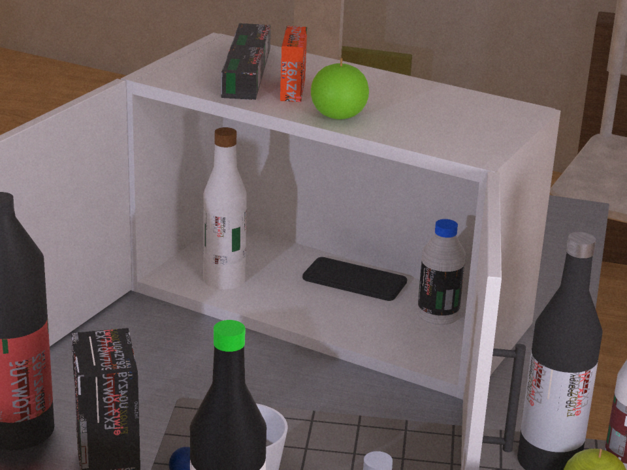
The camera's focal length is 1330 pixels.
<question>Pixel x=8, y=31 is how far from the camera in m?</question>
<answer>4.97</answer>
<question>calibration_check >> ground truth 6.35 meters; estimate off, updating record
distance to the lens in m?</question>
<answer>6.35</answer>
